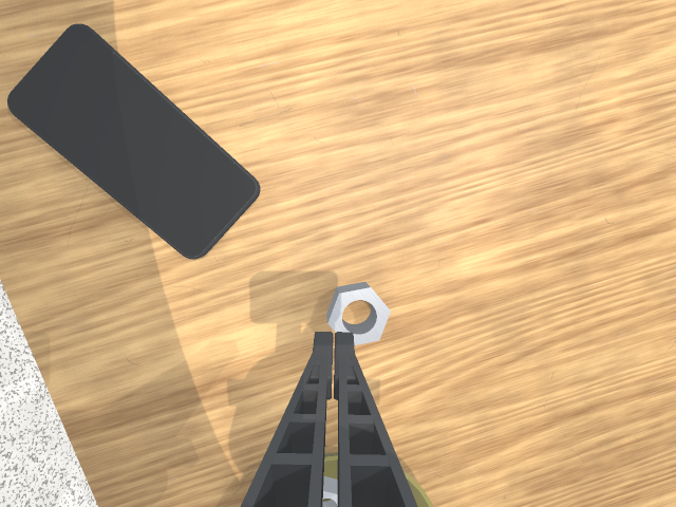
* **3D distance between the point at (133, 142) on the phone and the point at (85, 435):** 21.1 centimetres
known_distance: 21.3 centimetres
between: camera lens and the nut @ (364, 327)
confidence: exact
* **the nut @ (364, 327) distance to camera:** 21.3 centimetres
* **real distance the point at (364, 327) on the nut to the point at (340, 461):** 14.3 centimetres
